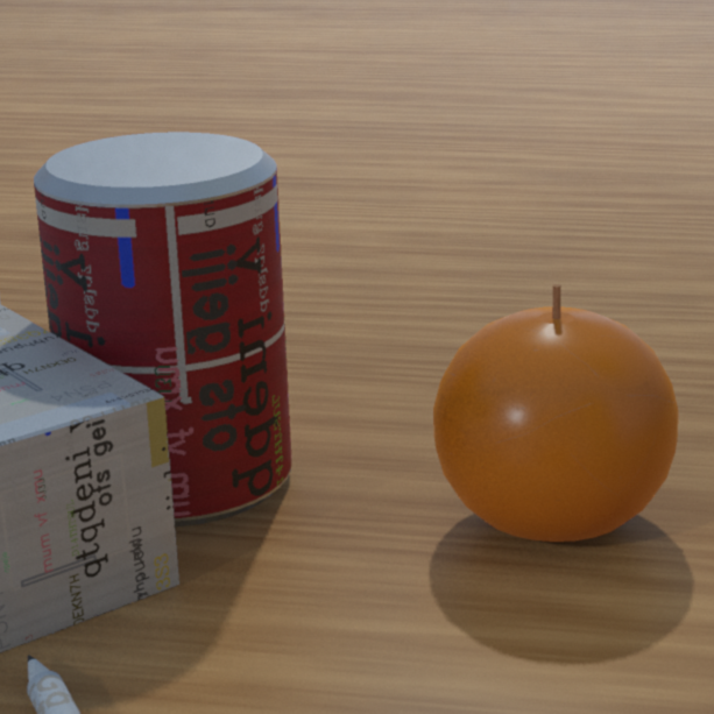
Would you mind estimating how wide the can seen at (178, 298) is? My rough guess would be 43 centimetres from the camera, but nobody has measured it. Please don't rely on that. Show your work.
Depth ≈ 50.4 cm
Opposite edges: (59, 336), (284, 321)
Size in pixels = √((284 − 59)² + (336 − 321)²) = 225 px
Focal length ≈ 1630 px
True size = depth × size in pixels / focal length = 50.4 × 225 / 1630 = 7.0 cm
